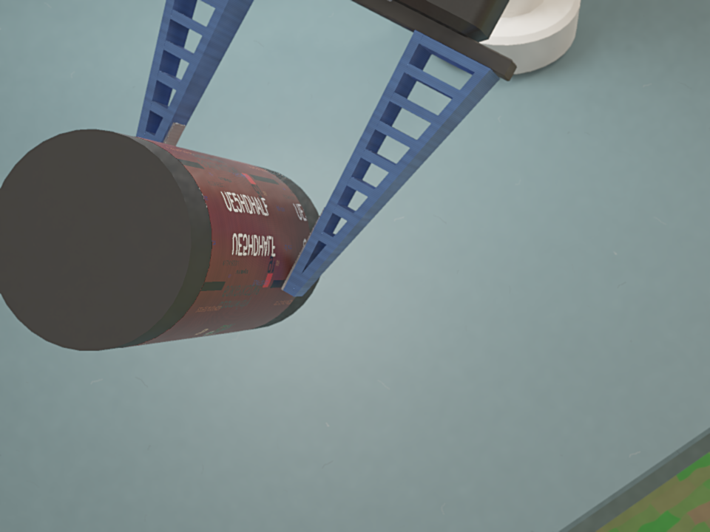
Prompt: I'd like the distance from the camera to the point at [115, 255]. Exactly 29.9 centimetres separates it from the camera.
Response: 29.9 centimetres, as you mentioned.

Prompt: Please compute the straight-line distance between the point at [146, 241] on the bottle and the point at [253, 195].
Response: It comes to 5.6 centimetres.

